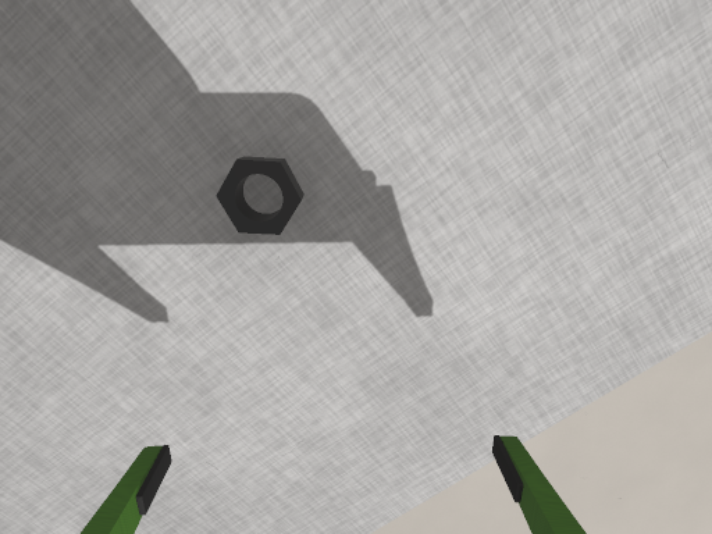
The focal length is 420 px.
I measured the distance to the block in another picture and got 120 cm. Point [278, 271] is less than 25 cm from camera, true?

Yes

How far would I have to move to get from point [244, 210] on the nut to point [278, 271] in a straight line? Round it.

3 cm

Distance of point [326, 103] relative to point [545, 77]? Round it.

8 cm

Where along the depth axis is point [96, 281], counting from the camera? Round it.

17 cm

